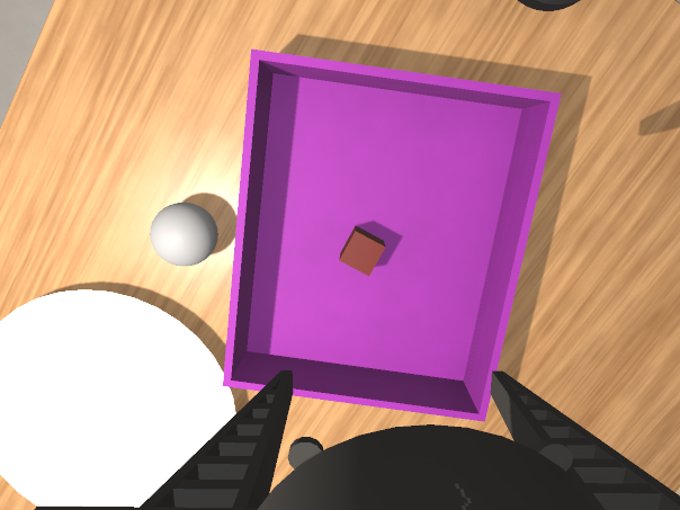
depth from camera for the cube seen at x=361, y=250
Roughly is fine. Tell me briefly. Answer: That's 39 cm.
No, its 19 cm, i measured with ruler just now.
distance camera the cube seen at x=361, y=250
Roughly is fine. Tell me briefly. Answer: Depth: 19 cm.
